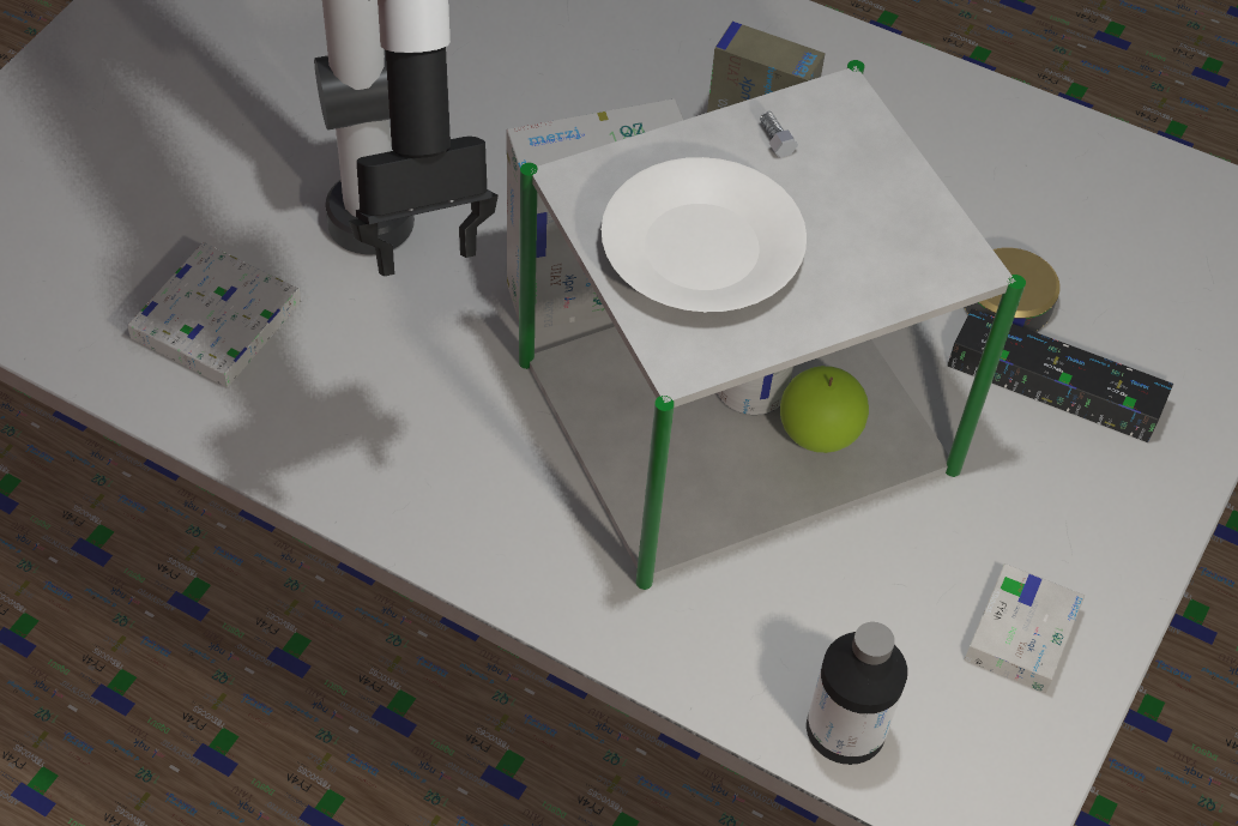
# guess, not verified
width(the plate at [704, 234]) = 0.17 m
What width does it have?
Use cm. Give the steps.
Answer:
Distance ≈ 151.3 cm
Endpoints: (602, 234), (805, 234)
Size in pixels = 805 − 602 = 203 px
Focal length ≈ 1920 px
Actual size = distance × size in pixels ÷ focal length = 151.3 × 203 ÷ 1920 = 16.0 cm
